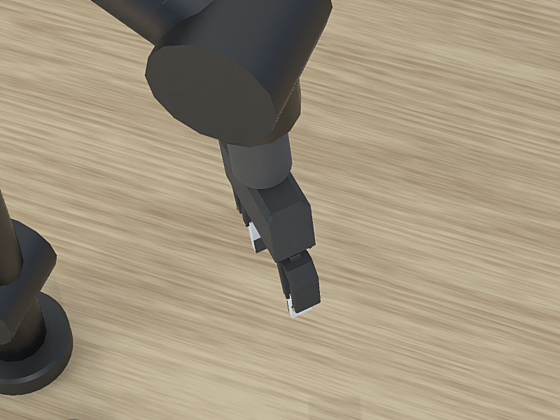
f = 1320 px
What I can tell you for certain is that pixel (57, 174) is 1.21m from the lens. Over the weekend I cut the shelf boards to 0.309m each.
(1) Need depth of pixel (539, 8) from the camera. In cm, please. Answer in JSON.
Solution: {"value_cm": 131.9}
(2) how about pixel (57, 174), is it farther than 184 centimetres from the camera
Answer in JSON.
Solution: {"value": false}
